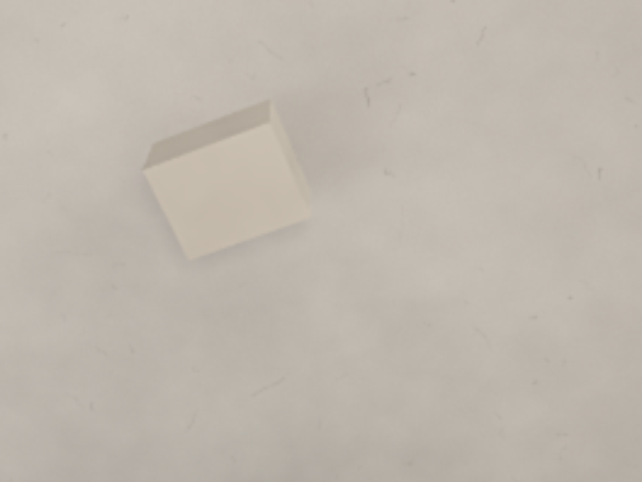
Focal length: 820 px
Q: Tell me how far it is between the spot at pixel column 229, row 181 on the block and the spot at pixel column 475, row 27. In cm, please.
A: 9.4
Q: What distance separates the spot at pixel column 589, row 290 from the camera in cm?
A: 31.7
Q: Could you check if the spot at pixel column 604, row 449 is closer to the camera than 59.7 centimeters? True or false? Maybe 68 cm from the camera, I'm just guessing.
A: true
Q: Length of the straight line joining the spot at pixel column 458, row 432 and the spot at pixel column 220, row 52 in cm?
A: 18.3
